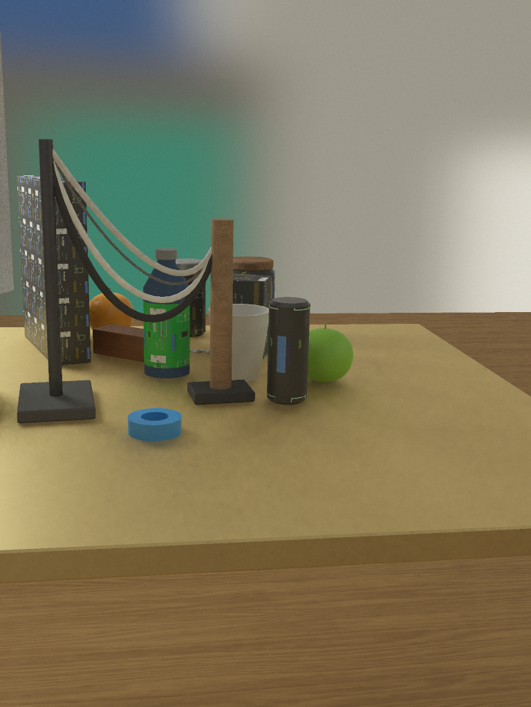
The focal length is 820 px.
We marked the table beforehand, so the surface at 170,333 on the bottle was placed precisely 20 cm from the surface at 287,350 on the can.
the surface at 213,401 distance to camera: 105.7 cm
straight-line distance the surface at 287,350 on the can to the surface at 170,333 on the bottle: 20 cm
